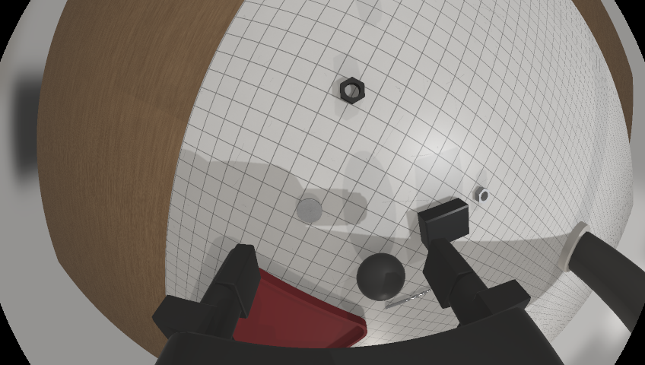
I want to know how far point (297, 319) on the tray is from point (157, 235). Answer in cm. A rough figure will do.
161

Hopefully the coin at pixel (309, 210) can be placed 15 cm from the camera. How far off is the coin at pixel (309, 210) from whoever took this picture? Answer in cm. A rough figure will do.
16

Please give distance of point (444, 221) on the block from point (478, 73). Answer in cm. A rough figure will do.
13

